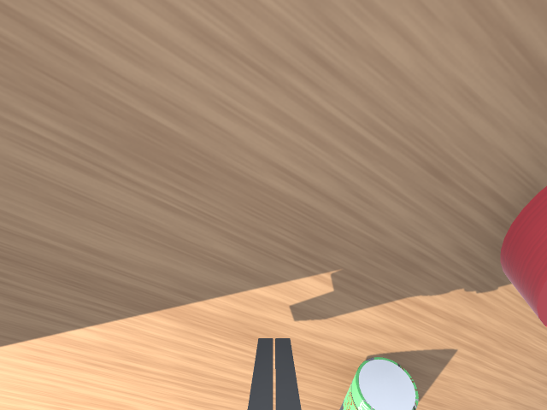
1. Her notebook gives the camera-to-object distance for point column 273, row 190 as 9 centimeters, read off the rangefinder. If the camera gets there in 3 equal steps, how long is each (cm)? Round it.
3
